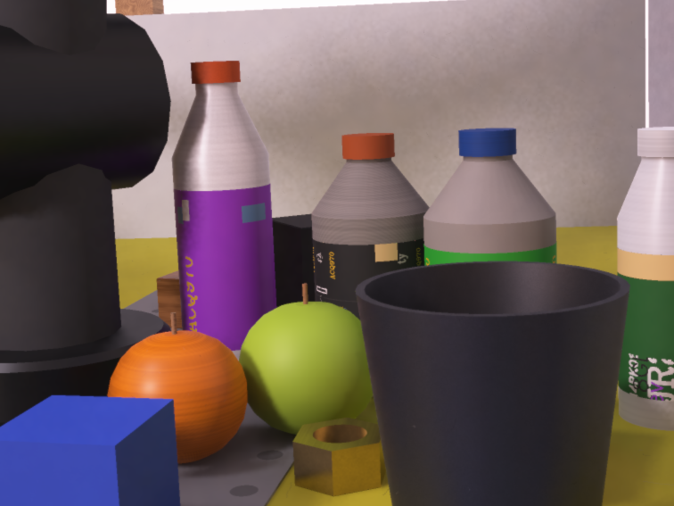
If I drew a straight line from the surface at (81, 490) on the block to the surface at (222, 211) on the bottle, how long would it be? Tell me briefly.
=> Roughly 274mm in a straight line.
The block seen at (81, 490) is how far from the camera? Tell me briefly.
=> The depth is 374mm.
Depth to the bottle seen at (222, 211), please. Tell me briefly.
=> Its depth is about 624mm.
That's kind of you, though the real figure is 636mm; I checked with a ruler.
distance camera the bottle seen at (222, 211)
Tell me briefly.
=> Depth: 636mm.
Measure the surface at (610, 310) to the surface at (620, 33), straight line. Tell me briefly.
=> 905mm
